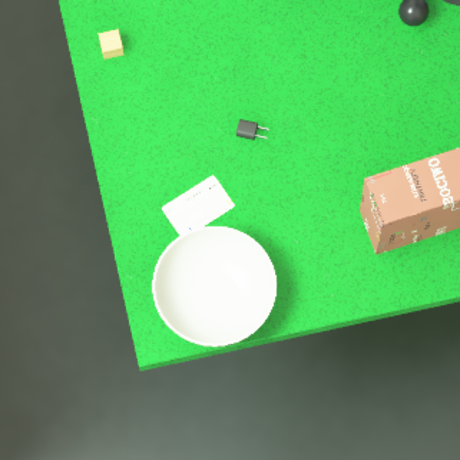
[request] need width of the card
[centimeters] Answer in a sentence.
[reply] I'd estimate 5 cm.
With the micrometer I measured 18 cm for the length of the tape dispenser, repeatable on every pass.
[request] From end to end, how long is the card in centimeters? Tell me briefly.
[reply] Roughly 8 cm at its longest.
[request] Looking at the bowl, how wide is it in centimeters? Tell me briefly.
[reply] Looks like 17 cm.
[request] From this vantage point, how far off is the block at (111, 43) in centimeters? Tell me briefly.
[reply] Roughly 310 cm.
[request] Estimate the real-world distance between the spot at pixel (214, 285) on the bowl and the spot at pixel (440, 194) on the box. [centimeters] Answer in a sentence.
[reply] They're about 34 cm apart.
